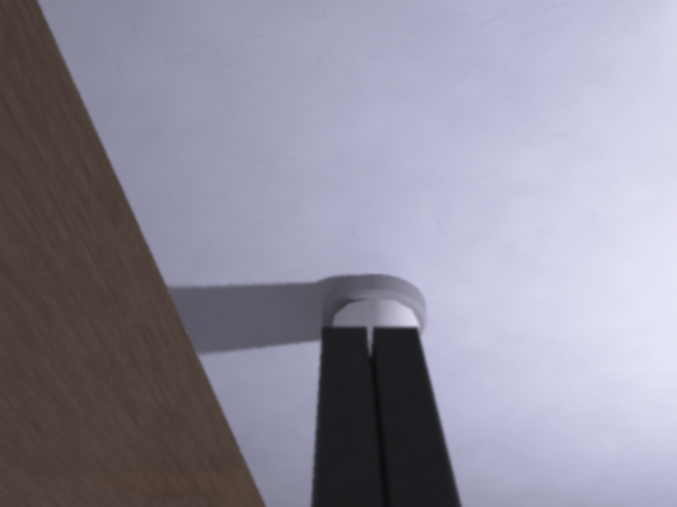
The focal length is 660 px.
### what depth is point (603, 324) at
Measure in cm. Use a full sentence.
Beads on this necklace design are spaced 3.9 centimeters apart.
Along the camera's viewing axis, point (603, 324) is 58.8 centimeters out.

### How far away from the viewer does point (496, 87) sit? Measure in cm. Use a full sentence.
Along the camera's viewing axis, point (496, 87) is 41.7 centimeters out.

